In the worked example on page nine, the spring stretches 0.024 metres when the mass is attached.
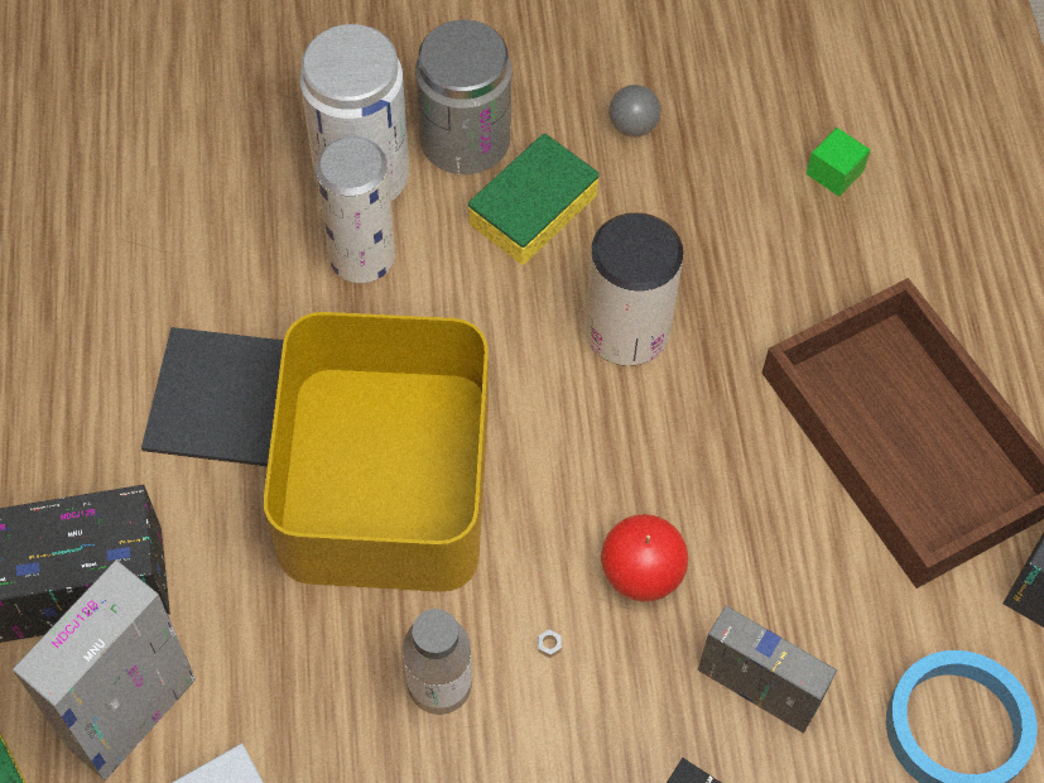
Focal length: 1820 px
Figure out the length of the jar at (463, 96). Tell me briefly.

Roughly 0.13 metres at its longest.

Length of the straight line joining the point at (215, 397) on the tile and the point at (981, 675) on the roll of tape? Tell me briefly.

About 0.59 metres apart.

